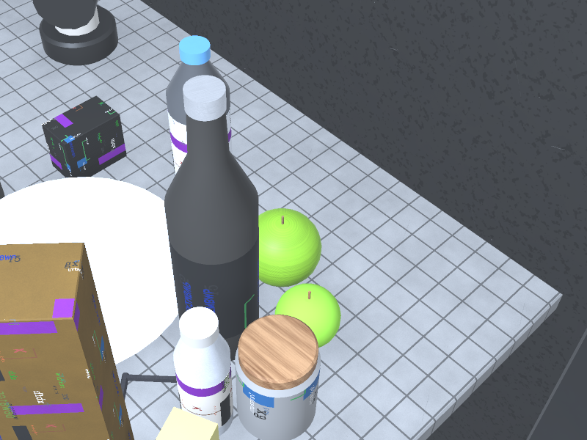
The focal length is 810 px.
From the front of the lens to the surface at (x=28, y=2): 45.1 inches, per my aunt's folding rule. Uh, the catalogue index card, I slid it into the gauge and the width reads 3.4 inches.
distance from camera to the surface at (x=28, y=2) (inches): 45.1
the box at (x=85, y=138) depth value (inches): 34.7
